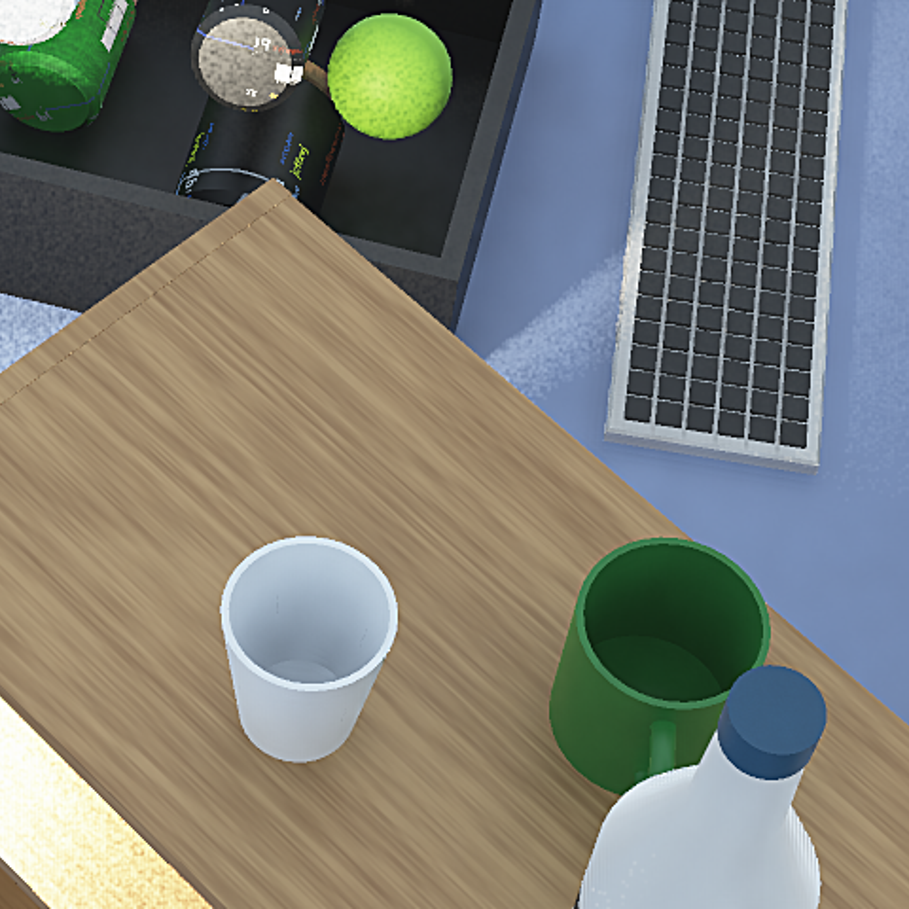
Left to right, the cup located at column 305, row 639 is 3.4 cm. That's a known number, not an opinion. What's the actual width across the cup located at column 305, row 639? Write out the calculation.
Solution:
Real size: about 3.4 cm (from the question)
There's nothing to calculate: the width is 3.4 cm.
